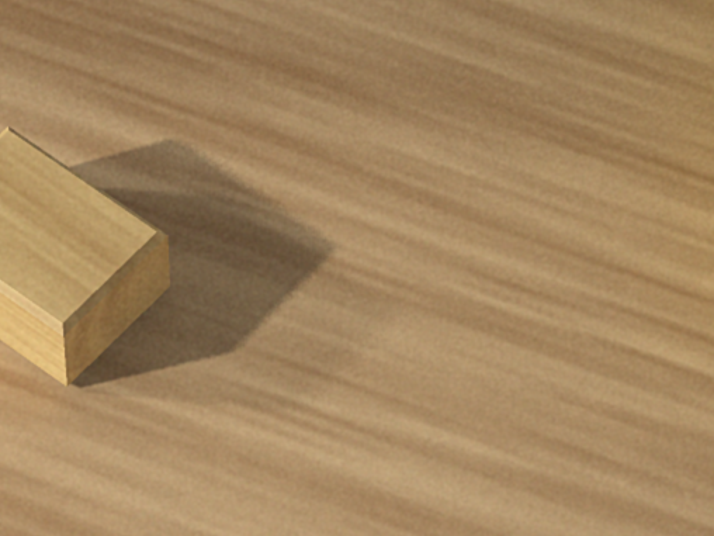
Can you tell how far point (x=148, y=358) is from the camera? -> 36.8 inches
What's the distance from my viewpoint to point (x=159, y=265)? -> 36.7 inches
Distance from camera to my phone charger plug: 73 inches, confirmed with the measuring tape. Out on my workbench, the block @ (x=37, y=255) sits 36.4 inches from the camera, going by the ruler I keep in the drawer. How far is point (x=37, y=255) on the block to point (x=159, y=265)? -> 0.8 inches
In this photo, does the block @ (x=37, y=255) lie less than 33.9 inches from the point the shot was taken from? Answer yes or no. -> no
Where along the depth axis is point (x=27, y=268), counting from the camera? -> 36.3 inches
